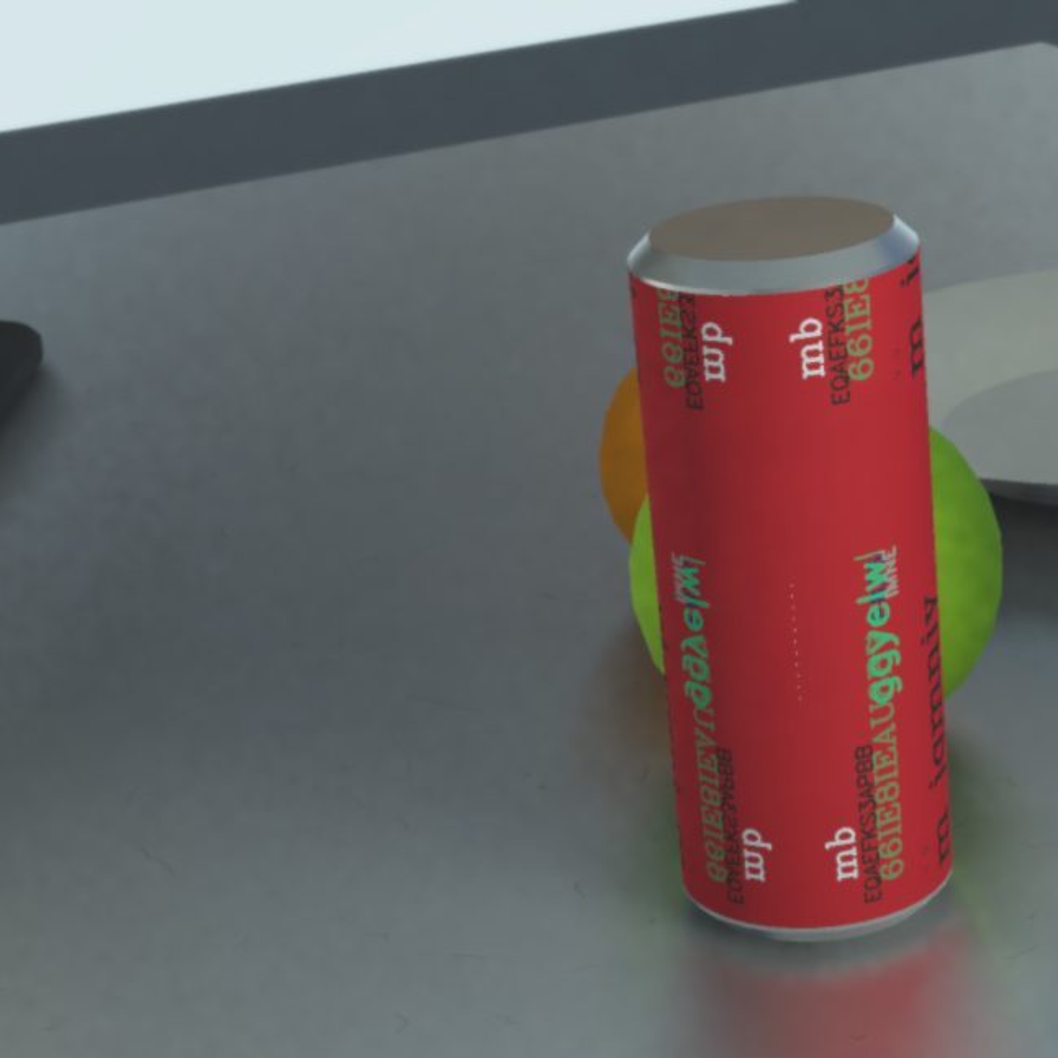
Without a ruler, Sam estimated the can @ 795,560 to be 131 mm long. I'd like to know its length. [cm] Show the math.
Distance from the camera ≈ 57.7 cm
Endpoints: (768, 199), (830, 938)
Span in pixels = √((830 − 768)² + (938 − 199)²) = 742 px
Focal length ≈ 3080 px
Real span = distance from the camera × span in pixels / focal length = 57.7 × 742 / 3080 = 13.9 cm
